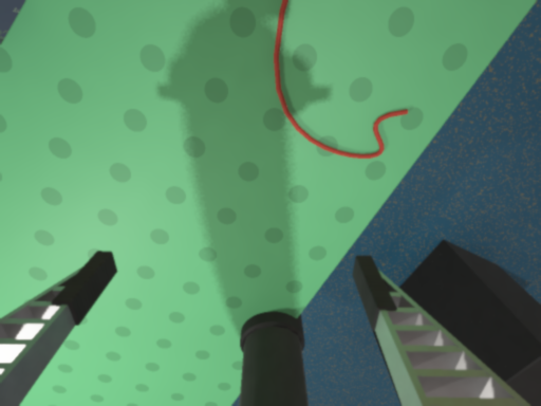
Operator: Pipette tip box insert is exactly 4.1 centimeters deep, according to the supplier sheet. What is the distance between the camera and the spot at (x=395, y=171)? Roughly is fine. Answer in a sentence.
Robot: In camera coordinates, the spot at (x=395, y=171) has a depth of 31 centimeters.
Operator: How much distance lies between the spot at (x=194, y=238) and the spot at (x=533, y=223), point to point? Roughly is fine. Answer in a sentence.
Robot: The spot at (x=194, y=238) and the spot at (x=533, y=223) are 149 centimeters apart.
